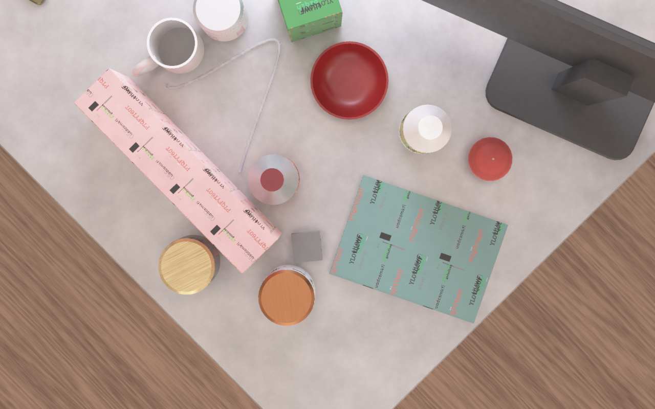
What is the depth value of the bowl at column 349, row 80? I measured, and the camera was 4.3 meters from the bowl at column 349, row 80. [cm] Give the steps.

Depth = 430.0 cm (from the question)
There's nothing to calculate: the depth is 430.0 cm.
